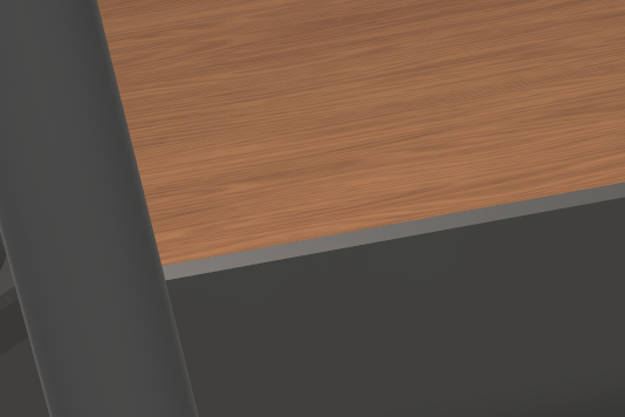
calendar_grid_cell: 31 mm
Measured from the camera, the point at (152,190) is 3747 mm away.
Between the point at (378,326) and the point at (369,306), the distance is 15 mm.
